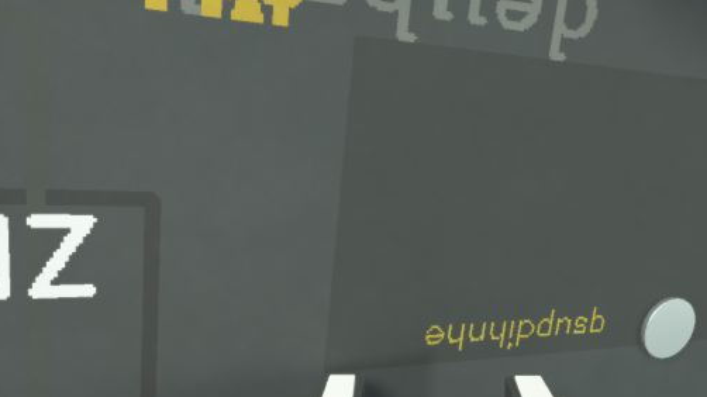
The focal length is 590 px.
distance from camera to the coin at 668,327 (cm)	20
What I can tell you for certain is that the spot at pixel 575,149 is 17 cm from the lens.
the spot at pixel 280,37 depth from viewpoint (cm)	14
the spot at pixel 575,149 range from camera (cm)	17
